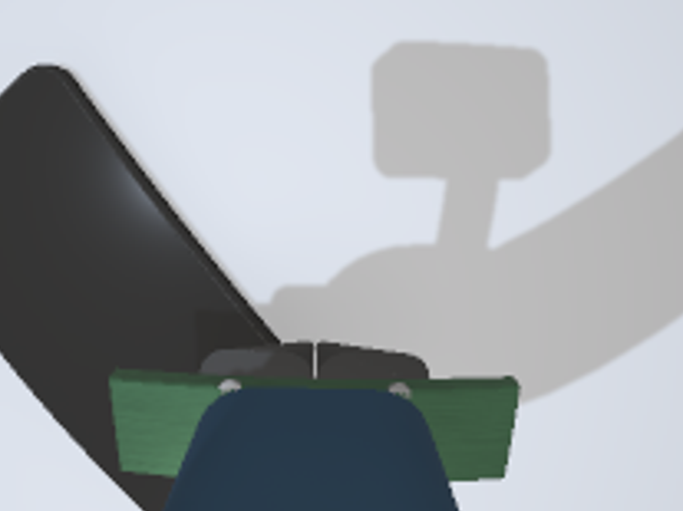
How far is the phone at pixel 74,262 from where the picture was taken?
Along the camera's viewing axis, the phone at pixel 74,262 is 15.3 centimetres out.
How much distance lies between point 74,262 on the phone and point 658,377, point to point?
Between point 74,262 on the phone and point 658,377, the distance is 20.2 centimetres.
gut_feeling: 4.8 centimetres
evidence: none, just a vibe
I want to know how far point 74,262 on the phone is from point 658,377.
The vector from point 74,262 on the phone to point 658,377 has a length of 20.2 centimetres.
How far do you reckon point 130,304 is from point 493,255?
In the real scene, point 130,304 and point 493,255 are separated by 11 centimetres, point to point.
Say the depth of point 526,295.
Point 526,295 has a depth from the camera of 17.3 centimetres.
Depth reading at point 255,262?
The depth of point 255,262 is 16.5 centimetres.
